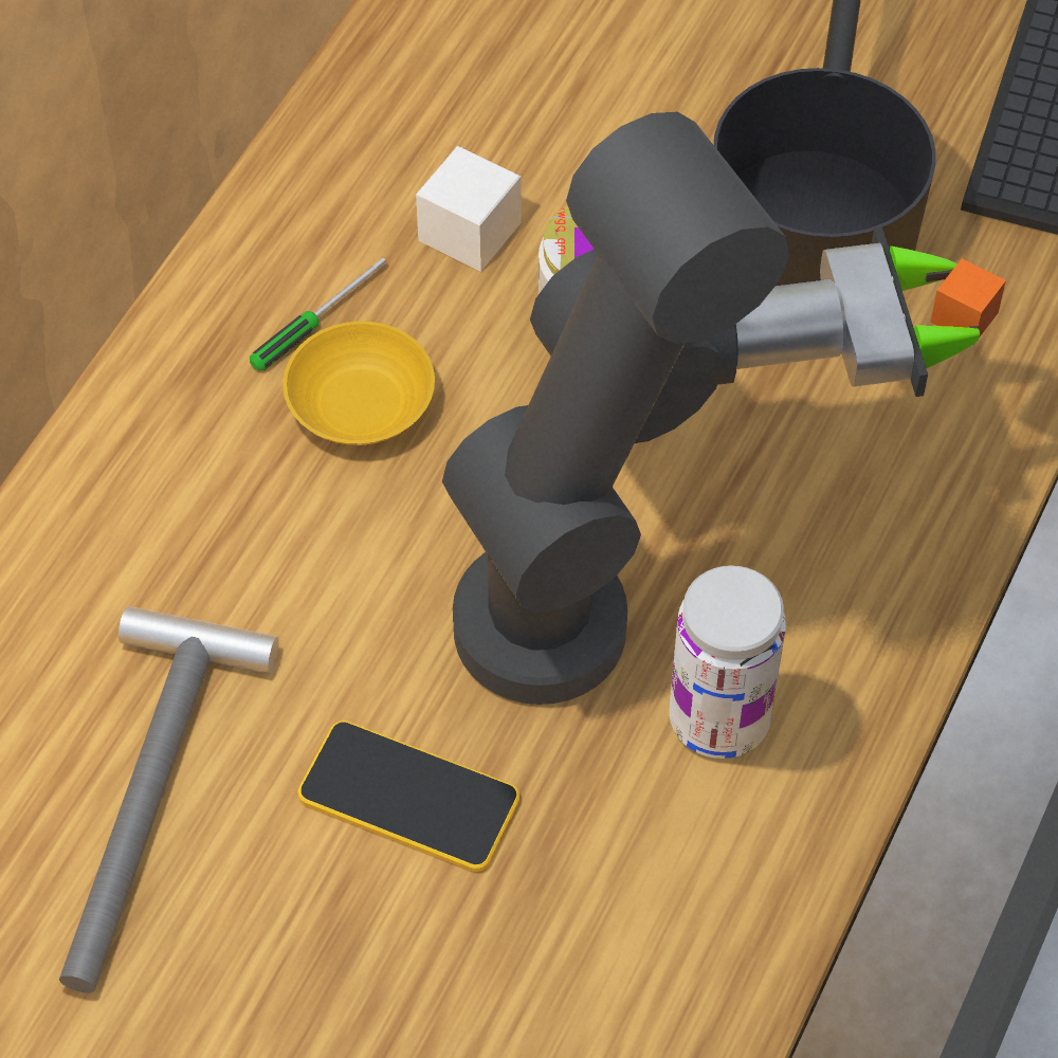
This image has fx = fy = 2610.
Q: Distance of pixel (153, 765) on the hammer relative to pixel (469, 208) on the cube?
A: 0.51 m
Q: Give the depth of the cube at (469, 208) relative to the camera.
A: 2.01 m
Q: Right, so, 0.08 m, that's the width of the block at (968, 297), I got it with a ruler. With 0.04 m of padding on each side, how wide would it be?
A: 0.16 m
